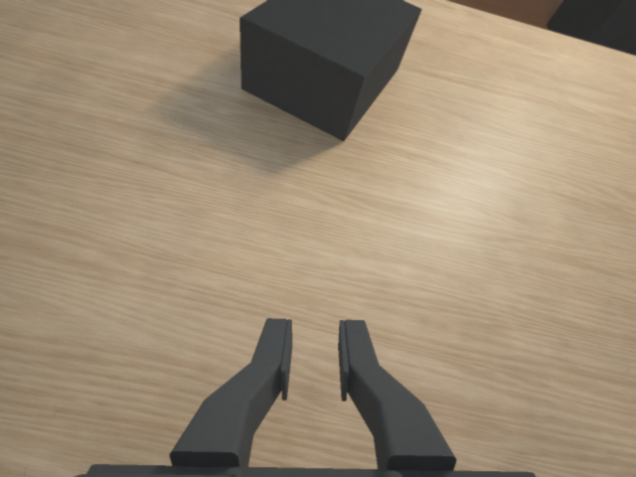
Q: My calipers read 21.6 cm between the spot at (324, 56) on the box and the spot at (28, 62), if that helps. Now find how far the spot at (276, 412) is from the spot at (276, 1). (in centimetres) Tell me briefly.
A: Straight line: 26.4 cm.
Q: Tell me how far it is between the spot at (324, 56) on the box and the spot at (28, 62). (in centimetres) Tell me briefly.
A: 21.6 cm, as you mentioned.
